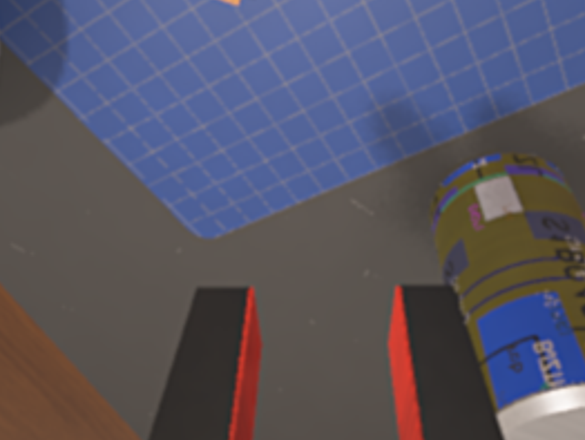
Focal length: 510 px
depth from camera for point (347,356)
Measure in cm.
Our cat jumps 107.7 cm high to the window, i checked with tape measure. 34.9
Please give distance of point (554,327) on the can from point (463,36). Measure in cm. 11.3
